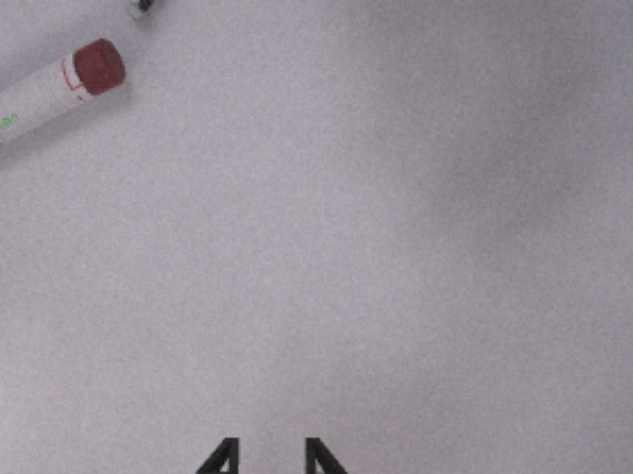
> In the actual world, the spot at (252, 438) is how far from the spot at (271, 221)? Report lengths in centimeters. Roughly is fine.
9 cm
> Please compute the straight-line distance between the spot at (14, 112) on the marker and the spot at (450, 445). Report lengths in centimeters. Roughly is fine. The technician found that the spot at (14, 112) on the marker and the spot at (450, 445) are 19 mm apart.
About 19 cm, going by the photo. Is 19 mm a typo?
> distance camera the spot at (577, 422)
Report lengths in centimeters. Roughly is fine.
20 cm
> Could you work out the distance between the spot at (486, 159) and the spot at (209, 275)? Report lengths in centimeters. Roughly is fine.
9 cm
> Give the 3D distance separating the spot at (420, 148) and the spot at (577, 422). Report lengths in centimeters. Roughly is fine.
14 cm
